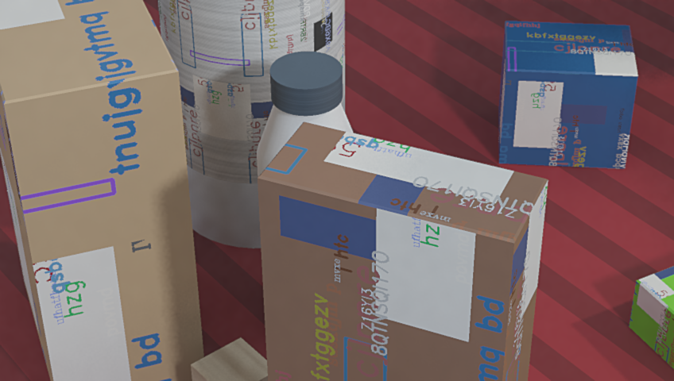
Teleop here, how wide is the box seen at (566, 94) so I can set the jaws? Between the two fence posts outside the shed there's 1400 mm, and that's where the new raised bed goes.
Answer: 69 mm
